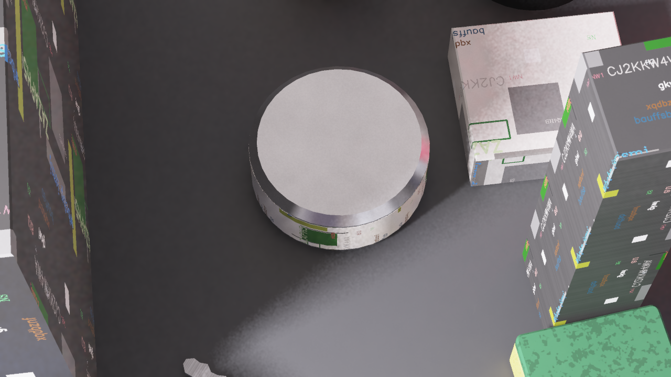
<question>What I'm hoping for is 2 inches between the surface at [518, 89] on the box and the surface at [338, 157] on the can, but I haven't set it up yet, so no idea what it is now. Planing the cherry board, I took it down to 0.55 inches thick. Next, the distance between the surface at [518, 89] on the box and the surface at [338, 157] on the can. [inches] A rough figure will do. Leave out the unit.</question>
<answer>4</answer>
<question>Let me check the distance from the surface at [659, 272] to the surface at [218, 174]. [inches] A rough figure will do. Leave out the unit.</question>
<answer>9</answer>
